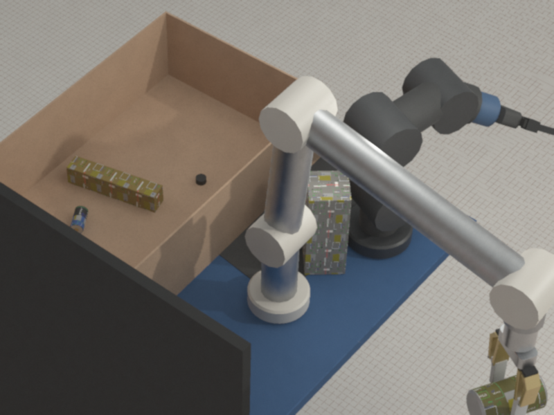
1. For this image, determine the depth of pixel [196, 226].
2.73 meters
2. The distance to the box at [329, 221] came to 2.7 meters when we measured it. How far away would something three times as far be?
8.1 meters
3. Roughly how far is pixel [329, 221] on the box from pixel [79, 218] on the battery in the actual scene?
0.49 meters
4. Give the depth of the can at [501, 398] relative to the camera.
2.47 meters
